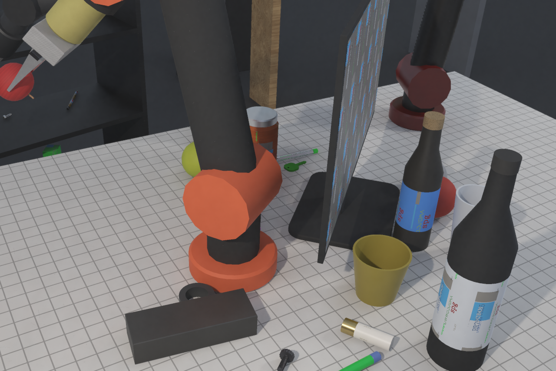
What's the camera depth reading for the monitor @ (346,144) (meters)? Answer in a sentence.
Seen from the camera, the monitor @ (346,144) lies at a depth of 0.886 metres.
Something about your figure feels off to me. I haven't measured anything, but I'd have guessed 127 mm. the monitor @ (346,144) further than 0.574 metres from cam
yes
